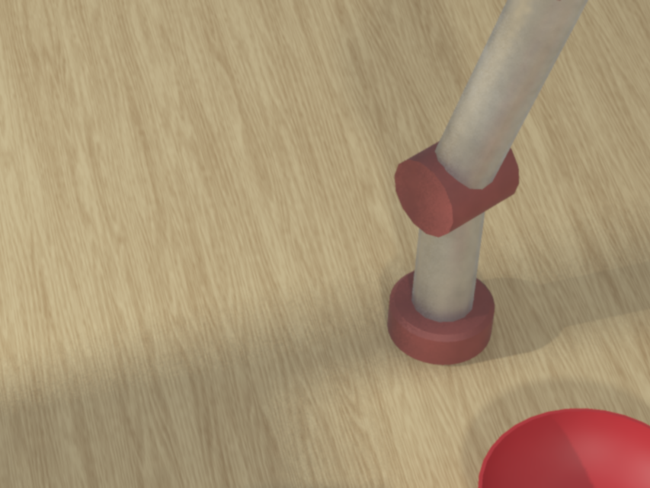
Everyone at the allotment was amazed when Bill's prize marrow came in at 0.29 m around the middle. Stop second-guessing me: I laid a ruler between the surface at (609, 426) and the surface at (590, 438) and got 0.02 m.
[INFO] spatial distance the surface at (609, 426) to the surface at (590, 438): 0.02 m.
